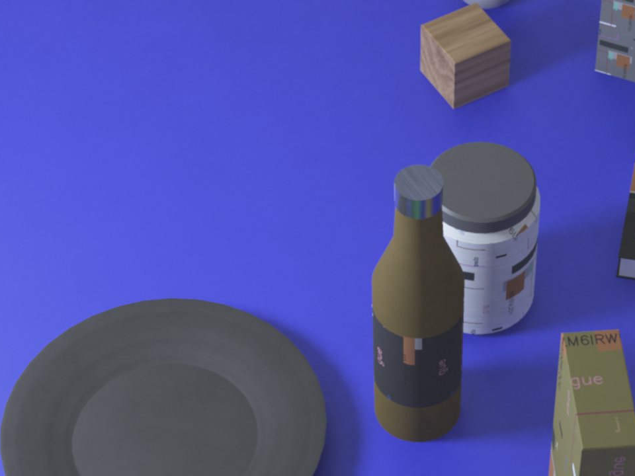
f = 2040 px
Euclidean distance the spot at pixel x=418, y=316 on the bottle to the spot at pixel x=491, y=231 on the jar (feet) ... 0.4
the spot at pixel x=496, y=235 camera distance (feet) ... 4.5
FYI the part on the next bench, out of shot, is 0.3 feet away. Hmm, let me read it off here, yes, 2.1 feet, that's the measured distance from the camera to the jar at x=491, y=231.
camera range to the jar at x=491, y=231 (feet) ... 2.1
